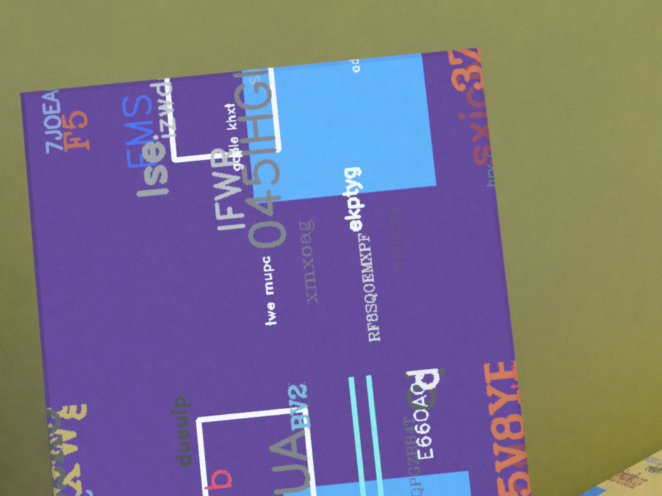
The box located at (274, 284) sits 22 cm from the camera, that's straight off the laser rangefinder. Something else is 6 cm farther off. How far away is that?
28 cm.
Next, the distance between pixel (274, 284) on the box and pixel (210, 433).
2.8 cm.
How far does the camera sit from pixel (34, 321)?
43.1 cm.
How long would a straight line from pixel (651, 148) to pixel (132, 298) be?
27.1 cm.
